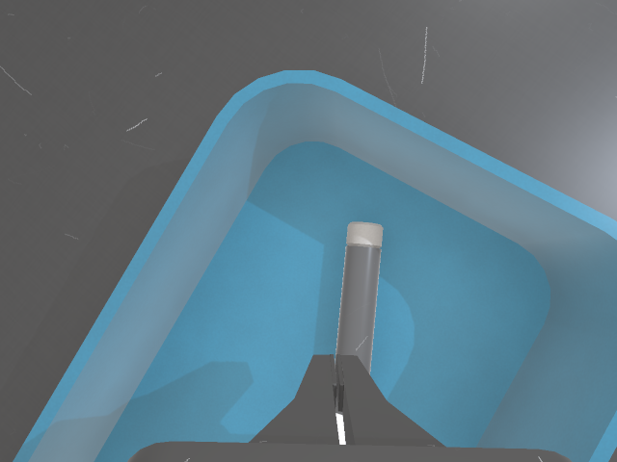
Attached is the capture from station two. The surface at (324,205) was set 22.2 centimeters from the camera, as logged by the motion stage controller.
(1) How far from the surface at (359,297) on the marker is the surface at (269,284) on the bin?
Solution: 5 centimeters
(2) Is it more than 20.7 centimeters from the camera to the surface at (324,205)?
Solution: yes
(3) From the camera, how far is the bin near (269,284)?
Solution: 22.1 centimeters
